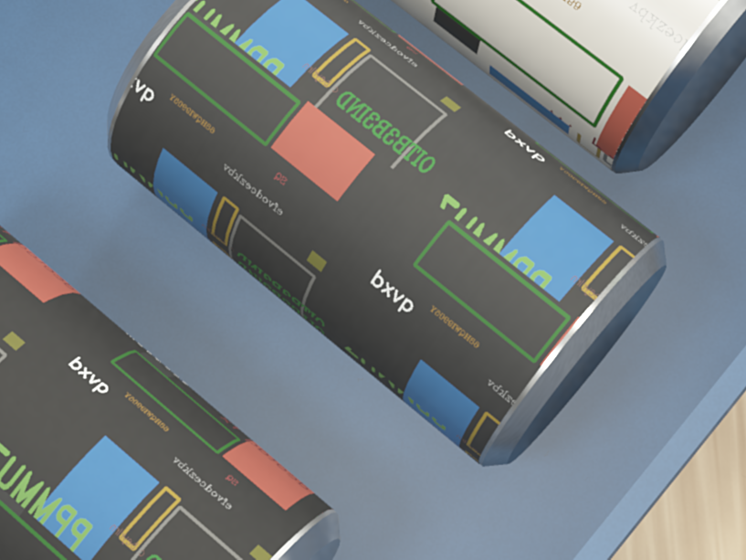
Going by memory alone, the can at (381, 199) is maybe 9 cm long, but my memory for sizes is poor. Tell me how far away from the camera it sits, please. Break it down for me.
Physical size ≈ 12.8 cm
Edge pixels: (157, 21), (593, 370)
Size in pixels = sqrt((593 - 157)^2 + (370 - 21)^2) = 558 px
Focal length ≈ 2060 px
Depth = focal length * physical size / size in pixels = 2060 * 12.8 / 558 = 47.3 cm
